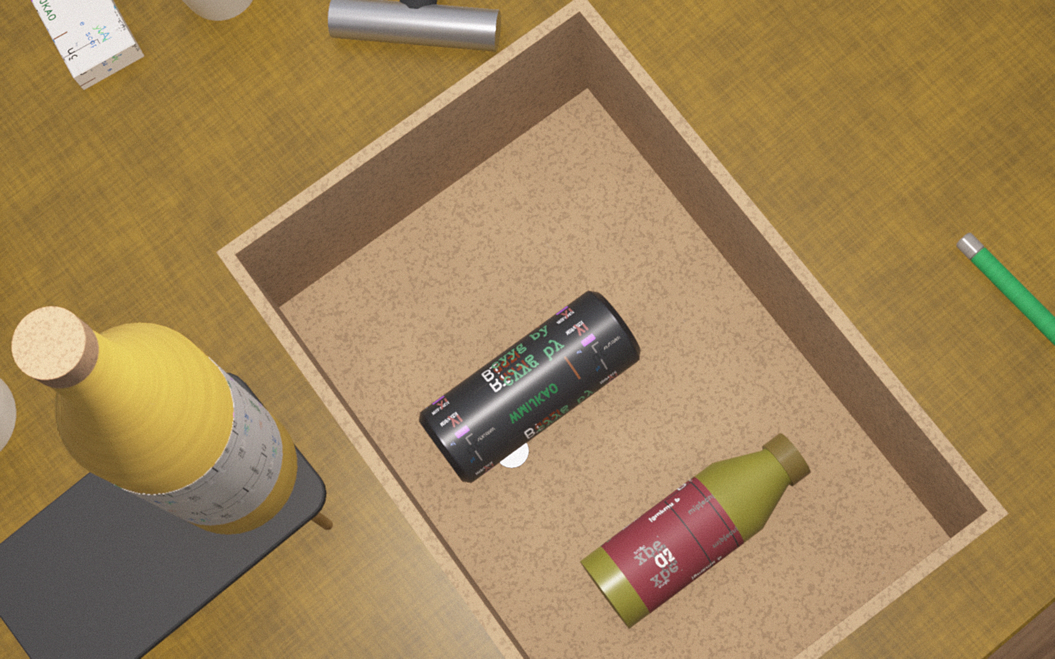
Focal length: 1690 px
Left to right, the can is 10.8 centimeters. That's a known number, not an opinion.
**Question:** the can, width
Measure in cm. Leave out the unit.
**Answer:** 10.8

